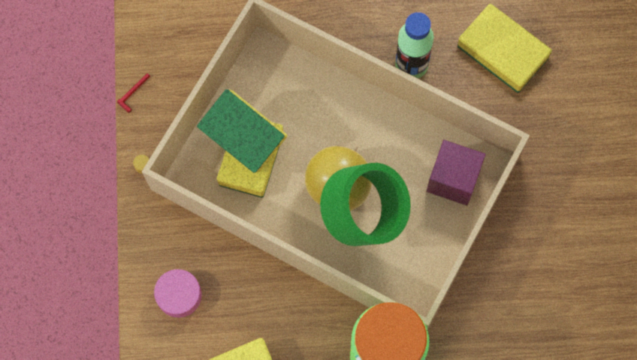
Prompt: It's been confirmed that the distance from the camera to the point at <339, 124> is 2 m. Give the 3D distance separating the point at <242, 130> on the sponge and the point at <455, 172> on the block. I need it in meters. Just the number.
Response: 0.34

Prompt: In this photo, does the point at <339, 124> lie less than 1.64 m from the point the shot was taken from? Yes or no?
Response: No.

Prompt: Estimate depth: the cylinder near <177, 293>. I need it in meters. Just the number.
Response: 1.89

